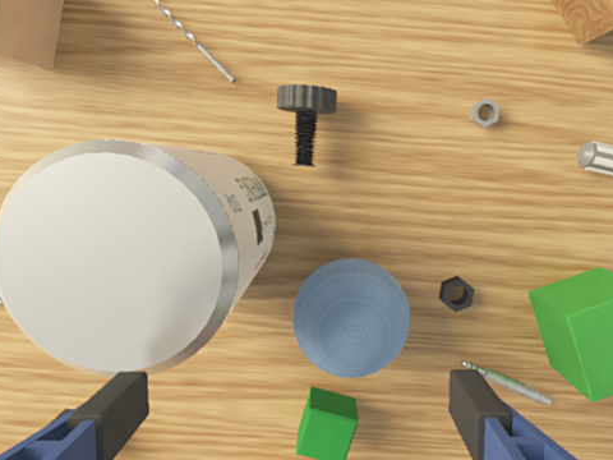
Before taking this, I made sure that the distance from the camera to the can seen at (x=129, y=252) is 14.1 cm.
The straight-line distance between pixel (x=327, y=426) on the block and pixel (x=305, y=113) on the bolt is 15.7 cm.
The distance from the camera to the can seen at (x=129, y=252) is 14.1 cm.
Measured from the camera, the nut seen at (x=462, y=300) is 24.5 cm away.
